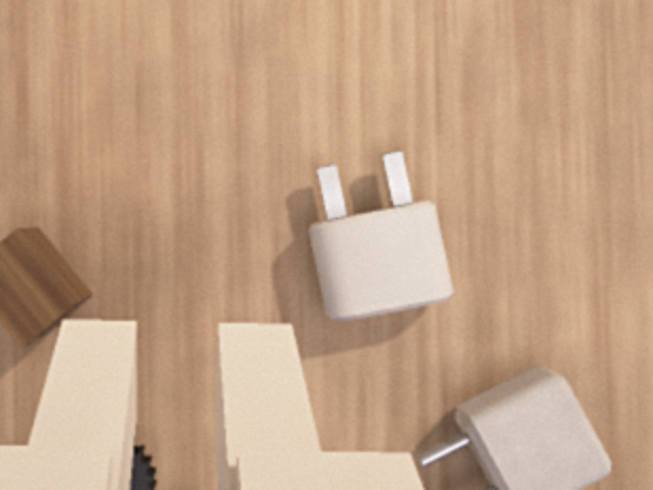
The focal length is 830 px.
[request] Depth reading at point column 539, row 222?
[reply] 0.299 metres or so.
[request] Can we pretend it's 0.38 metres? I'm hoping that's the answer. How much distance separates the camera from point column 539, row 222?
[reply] About 0.299 metres.
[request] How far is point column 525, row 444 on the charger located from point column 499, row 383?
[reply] About 0.026 metres apart.
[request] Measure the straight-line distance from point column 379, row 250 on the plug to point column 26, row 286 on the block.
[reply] That's roughly 0.114 metres.
